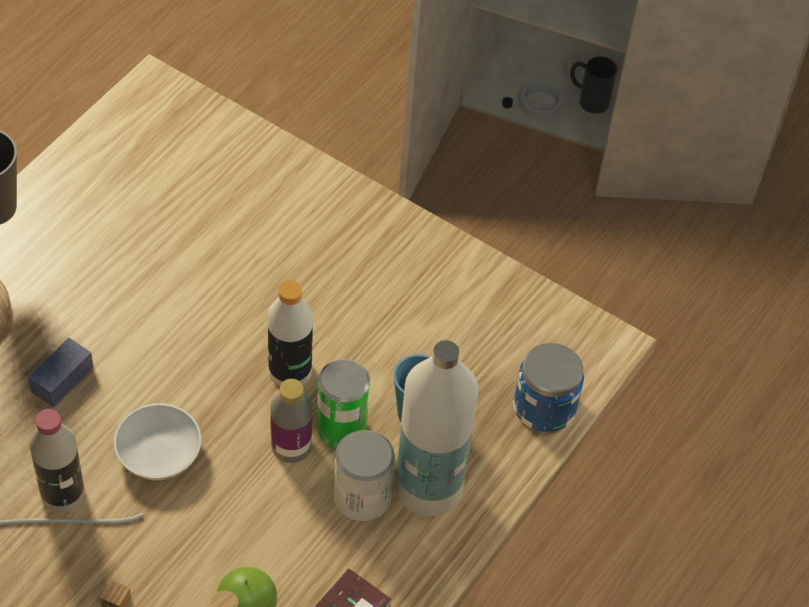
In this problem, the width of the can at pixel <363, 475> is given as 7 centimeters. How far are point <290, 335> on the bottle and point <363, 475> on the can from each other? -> It comes to 22 centimeters.
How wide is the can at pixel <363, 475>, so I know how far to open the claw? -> 7 centimeters
